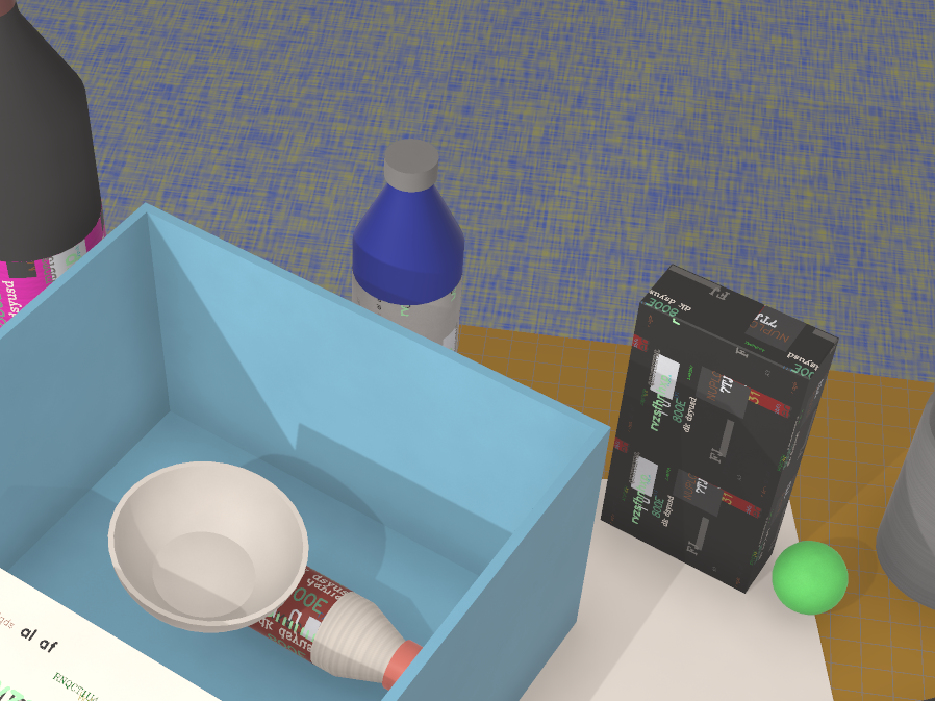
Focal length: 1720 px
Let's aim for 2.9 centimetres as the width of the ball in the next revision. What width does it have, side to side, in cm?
About 4.2 centimetres
